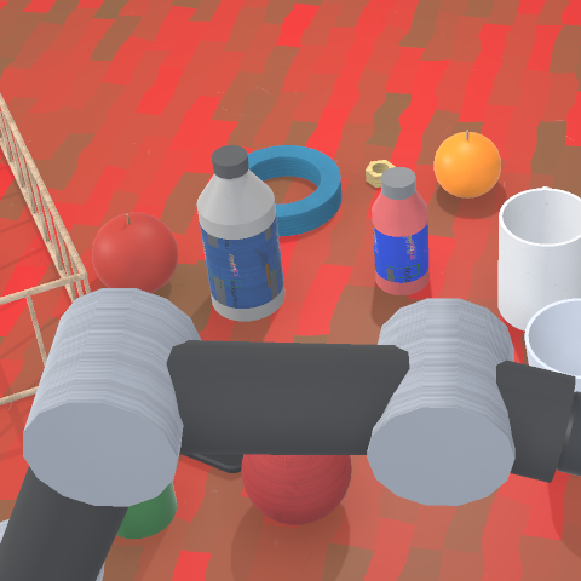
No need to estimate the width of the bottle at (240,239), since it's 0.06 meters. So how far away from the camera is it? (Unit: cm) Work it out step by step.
Actual span ≈ 6.0 cm (your figure)
Edge pixels: (202, 237), (278, 228)
Span in the image = sqrt((278 - 202)^2 + (237 - 228)^2) = 77 px
Focal length ≈ 1490 px
Depth = focal length * actual span / span in the image = 1490 * 6.0 / 77 = 116.1 cm
